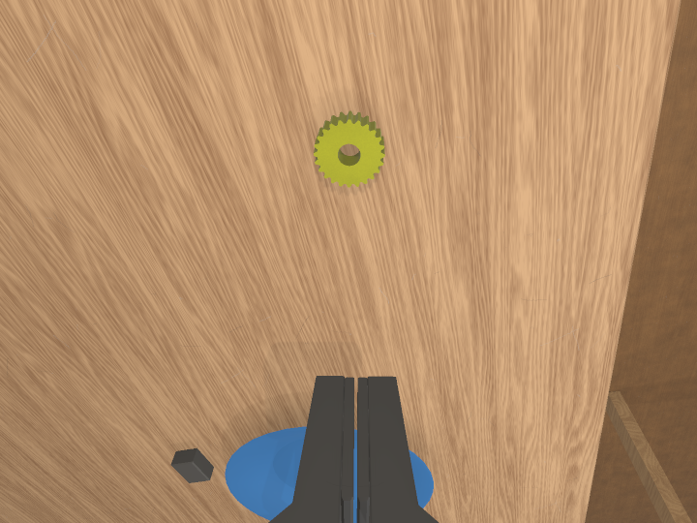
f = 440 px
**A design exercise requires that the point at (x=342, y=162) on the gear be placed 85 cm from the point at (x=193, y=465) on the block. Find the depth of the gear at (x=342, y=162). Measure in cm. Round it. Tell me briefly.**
Looks like 26 cm.

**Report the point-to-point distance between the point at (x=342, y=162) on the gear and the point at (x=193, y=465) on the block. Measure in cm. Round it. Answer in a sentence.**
That's roughly 38 cm.

